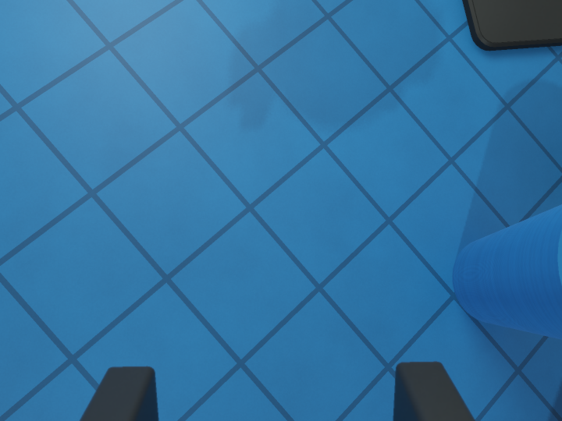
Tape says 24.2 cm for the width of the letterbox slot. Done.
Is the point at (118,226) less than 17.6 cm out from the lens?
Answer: no
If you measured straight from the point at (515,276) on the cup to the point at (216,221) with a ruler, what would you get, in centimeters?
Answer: 14.3 cm
